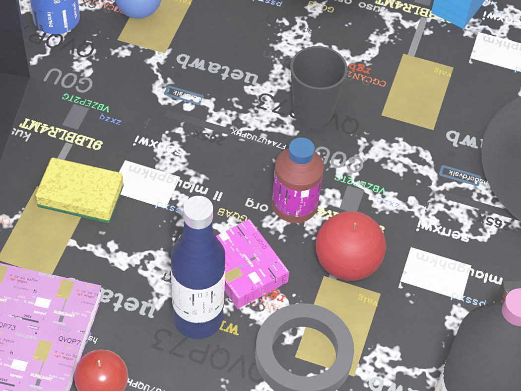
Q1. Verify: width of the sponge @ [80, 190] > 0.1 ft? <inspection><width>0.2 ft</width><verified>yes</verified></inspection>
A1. Yes.

